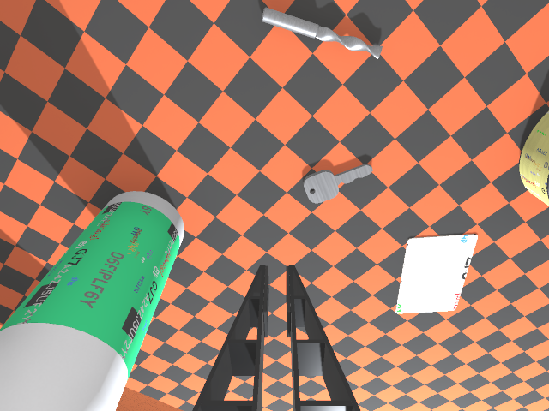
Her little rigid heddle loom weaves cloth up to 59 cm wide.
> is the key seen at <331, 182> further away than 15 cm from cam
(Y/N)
Y
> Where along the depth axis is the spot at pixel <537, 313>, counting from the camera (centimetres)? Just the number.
29.8
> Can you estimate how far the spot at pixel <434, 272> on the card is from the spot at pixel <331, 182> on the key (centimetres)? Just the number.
12.7
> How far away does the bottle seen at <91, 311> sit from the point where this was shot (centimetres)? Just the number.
14.4
